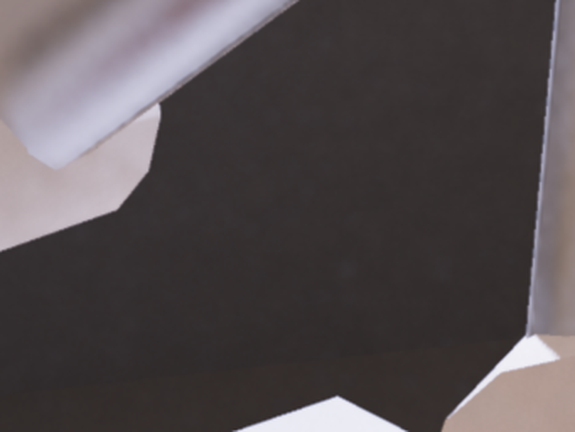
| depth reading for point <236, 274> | 118 in |
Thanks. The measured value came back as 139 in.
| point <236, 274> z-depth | 139 in |
